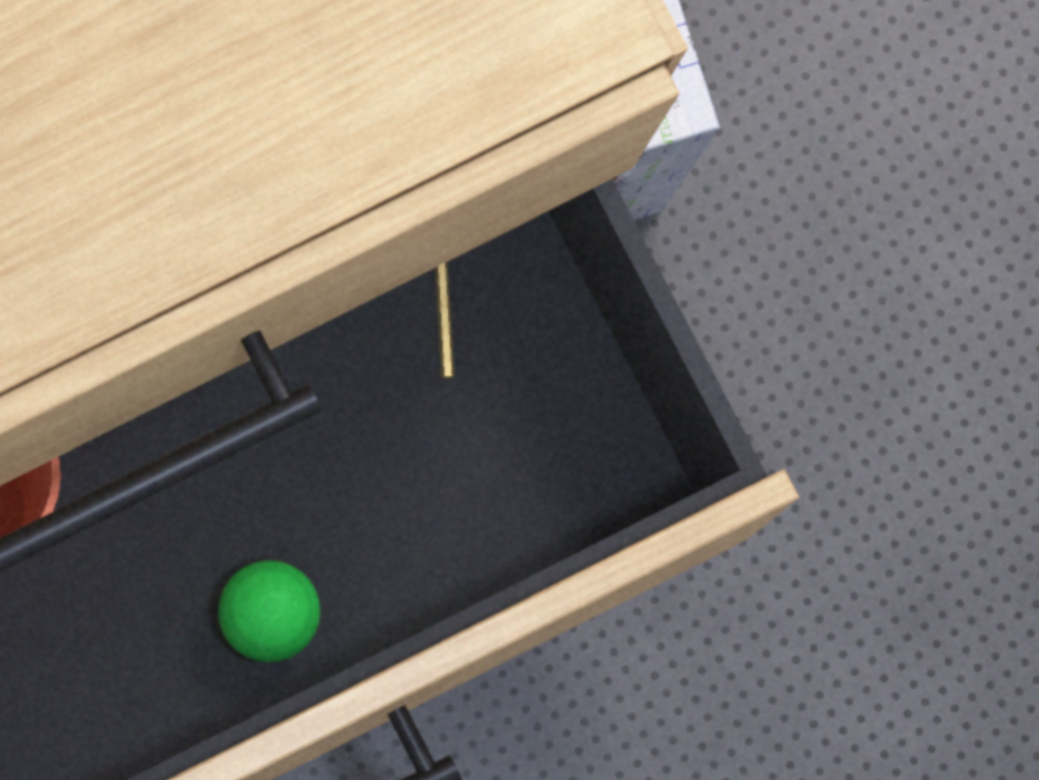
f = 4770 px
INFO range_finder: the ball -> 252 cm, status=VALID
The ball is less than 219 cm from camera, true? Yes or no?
No.

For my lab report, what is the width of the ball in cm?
5 cm.

